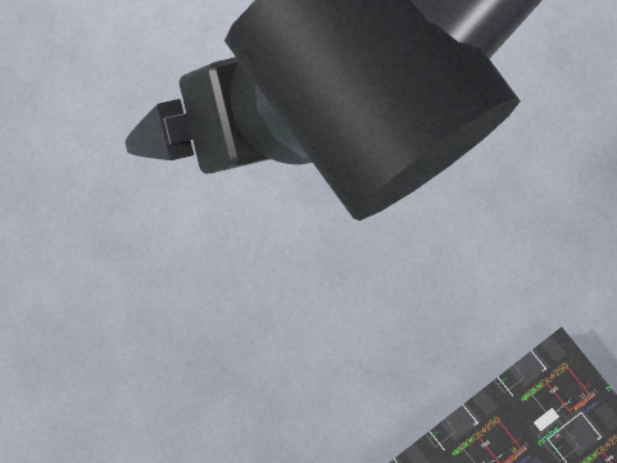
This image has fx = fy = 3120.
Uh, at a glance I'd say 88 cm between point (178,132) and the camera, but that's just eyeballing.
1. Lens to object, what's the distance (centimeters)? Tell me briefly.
The distance between the lens and point (178,132) is 163 cm.
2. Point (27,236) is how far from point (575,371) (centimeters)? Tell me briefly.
From point (575,371) to point (27,236) it is 37 cm.
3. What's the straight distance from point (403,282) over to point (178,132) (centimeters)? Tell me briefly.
Between point (403,282) and point (178,132), the distance is 48 cm.
